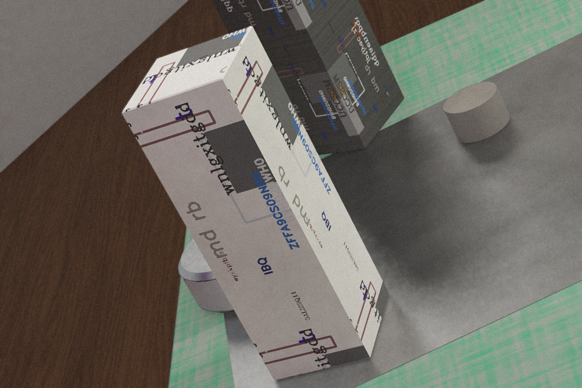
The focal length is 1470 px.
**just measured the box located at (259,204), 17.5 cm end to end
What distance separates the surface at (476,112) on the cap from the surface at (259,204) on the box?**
22.1 cm

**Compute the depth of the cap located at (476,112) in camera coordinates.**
86.7 cm

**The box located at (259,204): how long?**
17.5 cm

